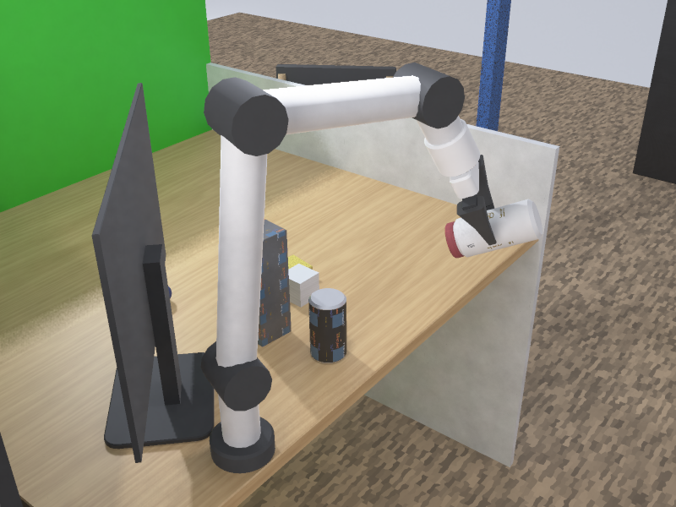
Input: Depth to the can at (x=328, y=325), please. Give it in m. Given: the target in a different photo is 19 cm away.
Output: 1.309 metres
